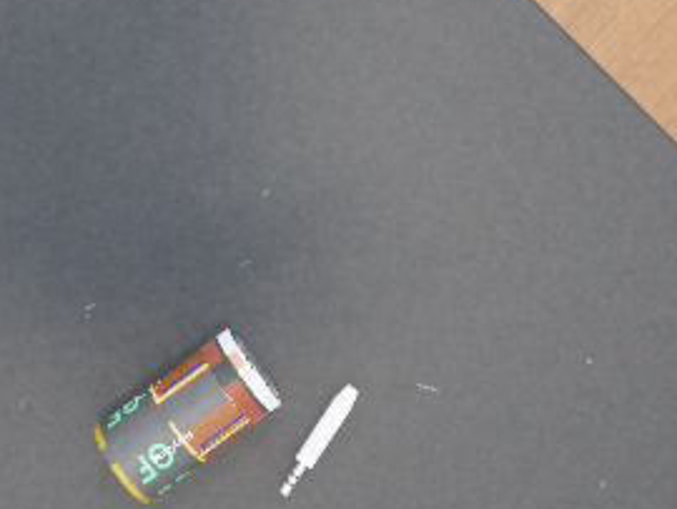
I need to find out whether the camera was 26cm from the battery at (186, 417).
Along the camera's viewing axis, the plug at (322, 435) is 45cm out.
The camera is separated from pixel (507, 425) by 47cm.
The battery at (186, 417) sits 42cm from the camera.
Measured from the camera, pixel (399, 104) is 45cm away.
